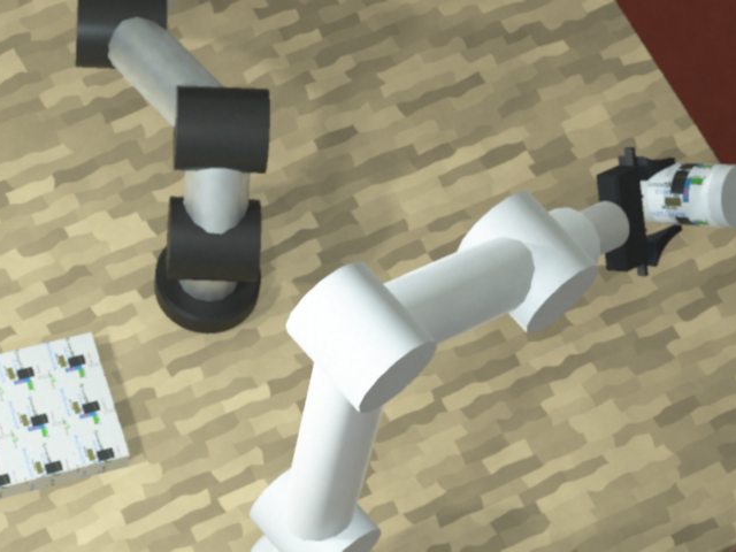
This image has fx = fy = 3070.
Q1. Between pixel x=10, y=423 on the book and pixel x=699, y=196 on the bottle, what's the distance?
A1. about 0.8 meters

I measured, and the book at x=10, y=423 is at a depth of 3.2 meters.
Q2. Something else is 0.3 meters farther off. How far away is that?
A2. 3.5 meters

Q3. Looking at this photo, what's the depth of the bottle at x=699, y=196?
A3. about 3 meters

